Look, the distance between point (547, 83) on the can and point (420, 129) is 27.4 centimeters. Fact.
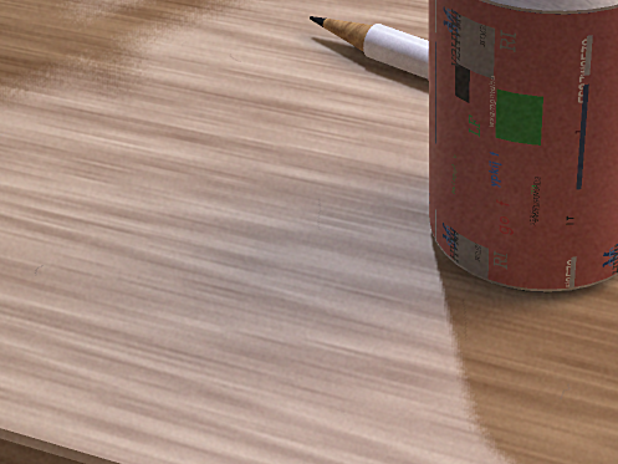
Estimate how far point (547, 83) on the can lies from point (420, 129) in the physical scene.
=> 27.4 centimeters
